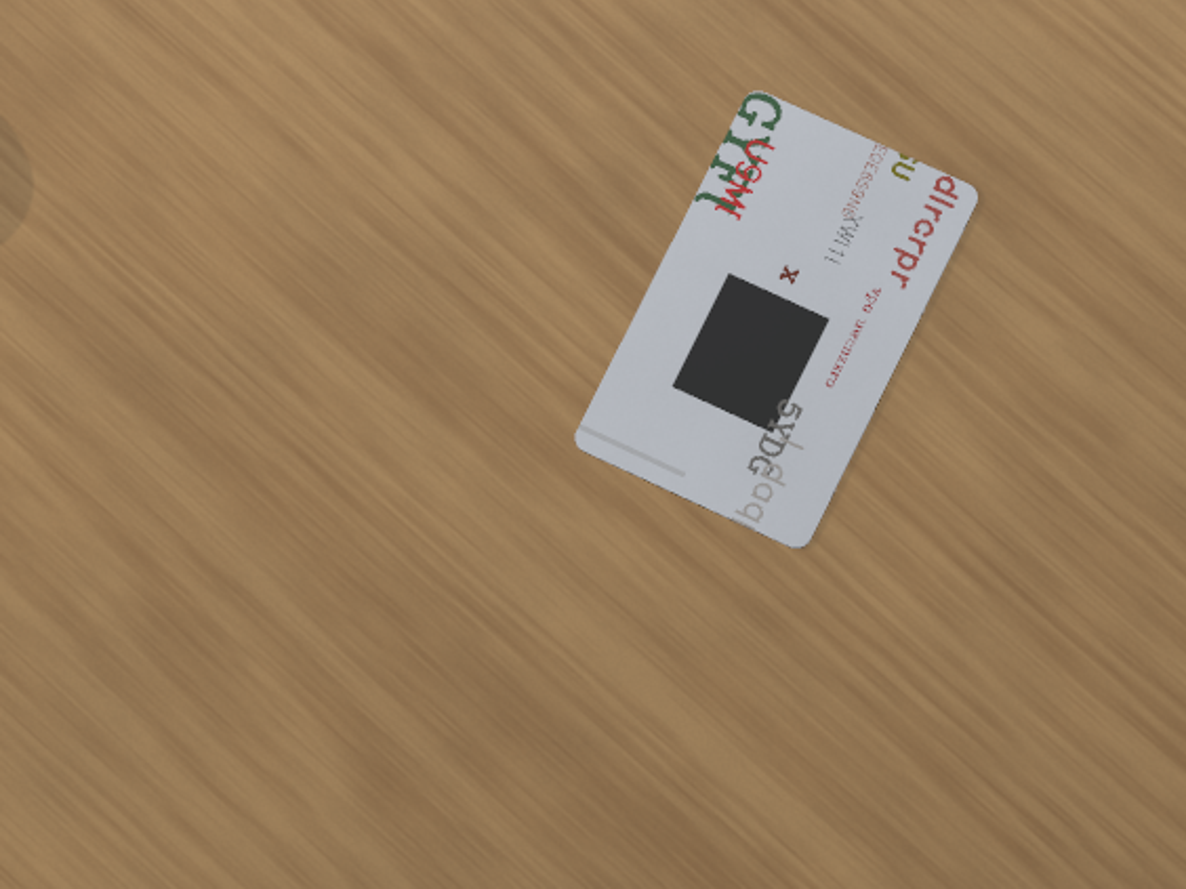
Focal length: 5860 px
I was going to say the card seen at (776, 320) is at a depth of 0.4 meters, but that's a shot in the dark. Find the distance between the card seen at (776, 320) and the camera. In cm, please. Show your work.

Real size ≈ 5.4 cm
Edges: (662, 261), (890, 374)
Apparent size = sqrt((890 - 662)^2 + (374 - 261)^2) = 254 px
Distance from the camera = focal length * real size / apparent size = 5860 * 5.4 / 254 = 124.6 cm
